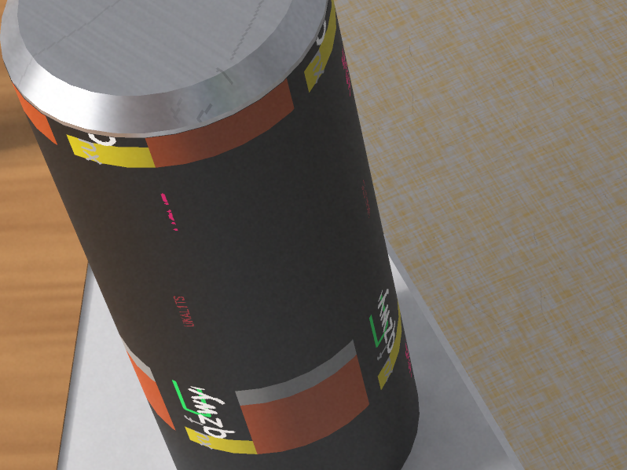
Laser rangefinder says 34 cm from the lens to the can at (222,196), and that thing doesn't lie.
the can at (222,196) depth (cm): 34
